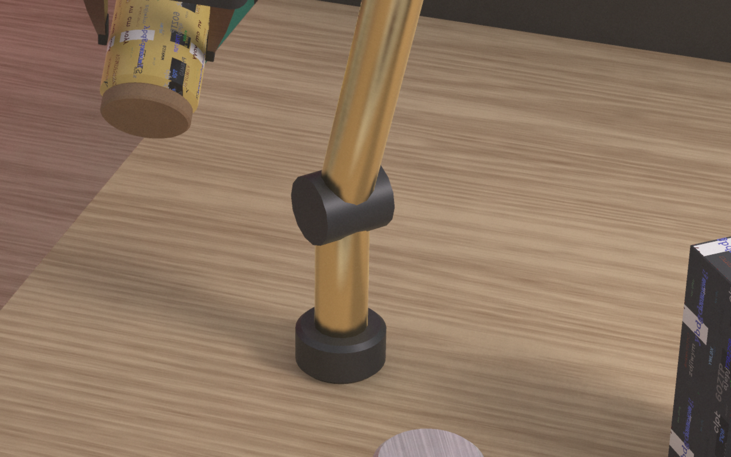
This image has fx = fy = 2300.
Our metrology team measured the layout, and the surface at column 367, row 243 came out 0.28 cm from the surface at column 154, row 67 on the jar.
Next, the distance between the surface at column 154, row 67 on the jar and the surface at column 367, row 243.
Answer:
It looks closer to 0.28 m, so I'd double-check that 0.28 cm.
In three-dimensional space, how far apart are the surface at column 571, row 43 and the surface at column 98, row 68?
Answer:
About 1.63 m.
